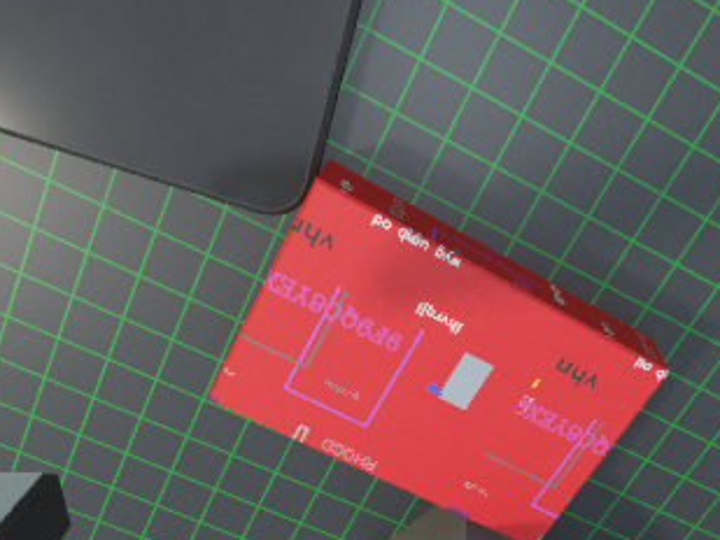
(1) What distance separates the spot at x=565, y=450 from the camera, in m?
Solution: approximately 0.191 metres
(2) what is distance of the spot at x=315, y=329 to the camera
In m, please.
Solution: approximately 0.187 metres
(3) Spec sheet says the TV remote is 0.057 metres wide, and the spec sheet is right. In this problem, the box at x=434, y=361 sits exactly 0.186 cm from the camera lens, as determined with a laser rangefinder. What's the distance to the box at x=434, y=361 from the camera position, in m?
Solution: 0.186 cm can't be right. It looks like about 0.186 metres.
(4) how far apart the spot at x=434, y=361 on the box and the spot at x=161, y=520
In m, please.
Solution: approximately 0.105 metres
